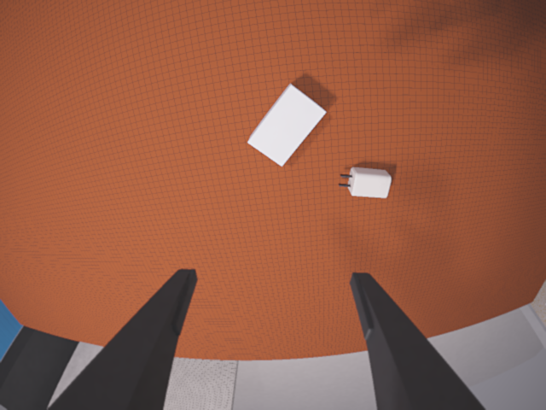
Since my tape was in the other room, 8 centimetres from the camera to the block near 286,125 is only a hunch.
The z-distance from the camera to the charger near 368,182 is 31 centimetres.
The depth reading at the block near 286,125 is 28 centimetres.
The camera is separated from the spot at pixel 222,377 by 130 centimetres.
